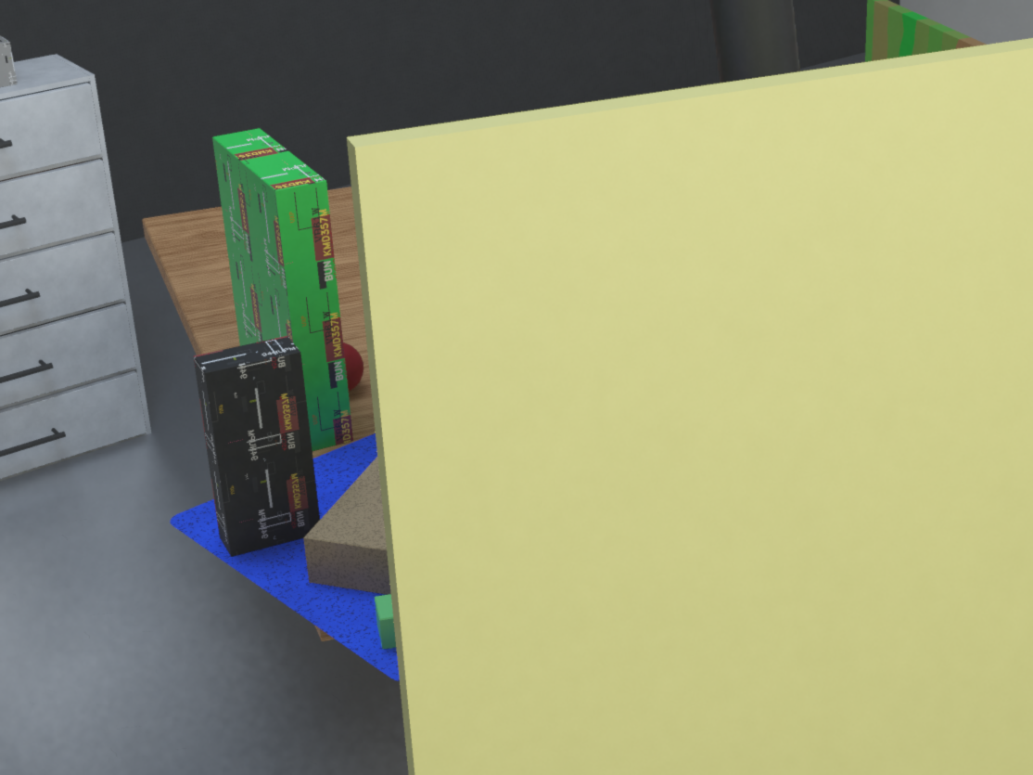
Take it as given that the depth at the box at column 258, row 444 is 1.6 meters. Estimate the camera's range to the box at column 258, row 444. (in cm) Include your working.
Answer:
Distance = 160.0 cm, as given
So the depth is 160.0 cm.
